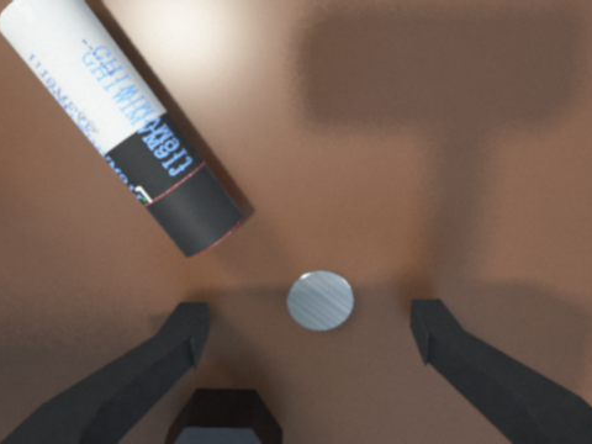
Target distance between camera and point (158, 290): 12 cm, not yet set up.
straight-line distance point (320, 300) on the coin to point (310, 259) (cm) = 1.3
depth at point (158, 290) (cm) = 13.9
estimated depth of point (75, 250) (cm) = 13.4
